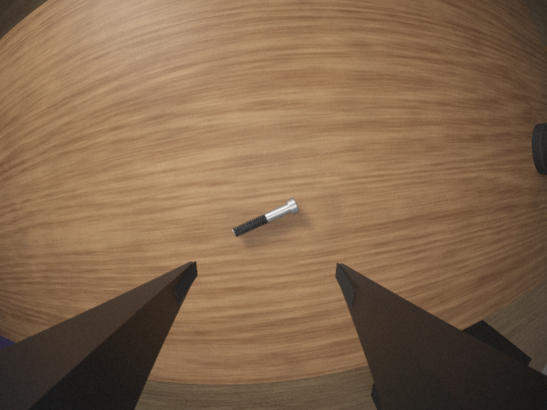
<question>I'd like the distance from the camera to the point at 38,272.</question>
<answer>~9.3 inches.</answer>
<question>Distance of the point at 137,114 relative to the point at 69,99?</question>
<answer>~4.4 inches.</answer>
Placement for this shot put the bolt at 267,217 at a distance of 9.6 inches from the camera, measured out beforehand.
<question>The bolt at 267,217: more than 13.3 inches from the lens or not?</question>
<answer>No.</answer>
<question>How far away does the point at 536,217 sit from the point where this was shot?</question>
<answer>~10.9 inches.</answer>
